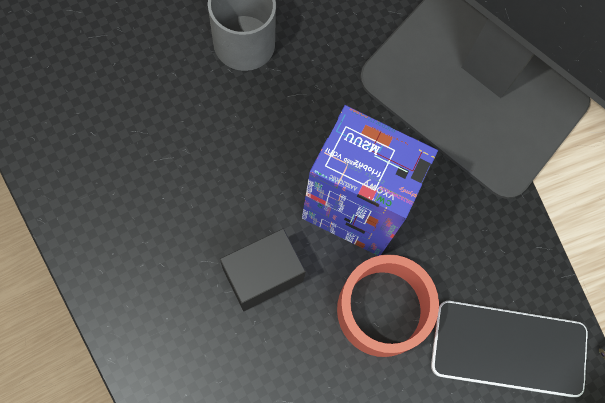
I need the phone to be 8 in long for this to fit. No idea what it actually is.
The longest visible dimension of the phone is 6 in.
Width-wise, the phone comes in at 3 in.
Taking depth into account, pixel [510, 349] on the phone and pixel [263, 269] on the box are 10 in apart.
